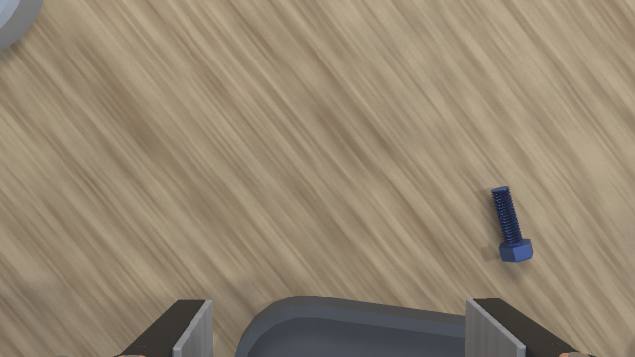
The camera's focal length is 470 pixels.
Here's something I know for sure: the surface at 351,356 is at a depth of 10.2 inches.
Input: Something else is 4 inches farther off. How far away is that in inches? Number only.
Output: 14.2
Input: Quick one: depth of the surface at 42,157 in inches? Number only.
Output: 10
